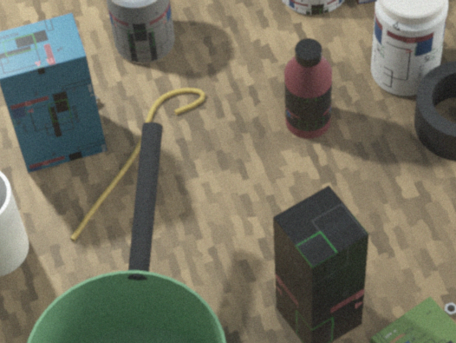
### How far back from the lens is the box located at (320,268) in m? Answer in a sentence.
The depth is 1.28 m.

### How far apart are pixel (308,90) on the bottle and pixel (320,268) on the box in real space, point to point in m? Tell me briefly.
approx 0.29 m

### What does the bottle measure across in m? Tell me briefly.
Approximately 0.05 m.

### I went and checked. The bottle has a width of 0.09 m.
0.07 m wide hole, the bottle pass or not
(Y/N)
N

